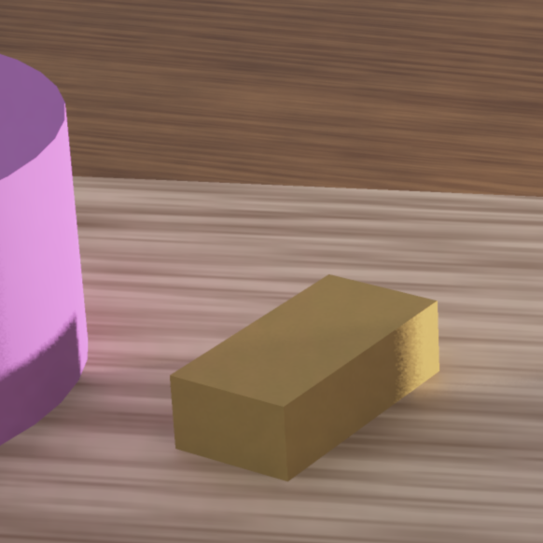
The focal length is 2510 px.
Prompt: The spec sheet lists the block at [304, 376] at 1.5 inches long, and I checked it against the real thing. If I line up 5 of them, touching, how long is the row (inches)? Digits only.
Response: 7.5

